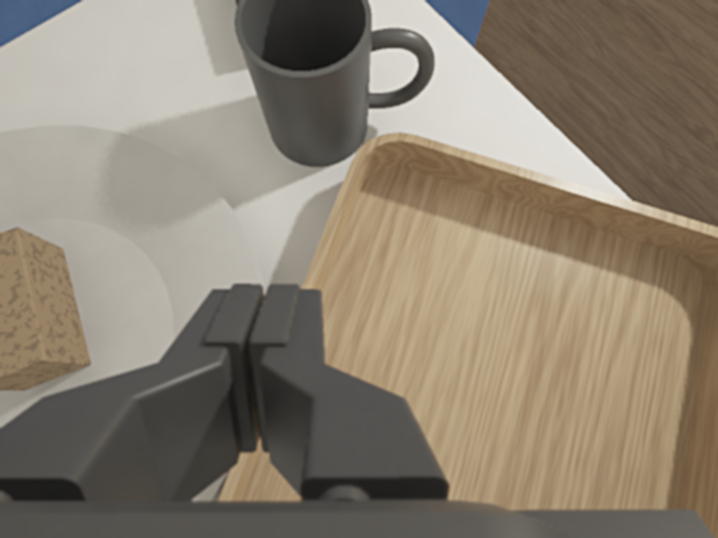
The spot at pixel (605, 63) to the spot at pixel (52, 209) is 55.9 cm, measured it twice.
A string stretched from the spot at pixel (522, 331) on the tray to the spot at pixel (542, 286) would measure 2.4 cm.
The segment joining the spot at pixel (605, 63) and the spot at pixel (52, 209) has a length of 55.9 cm.
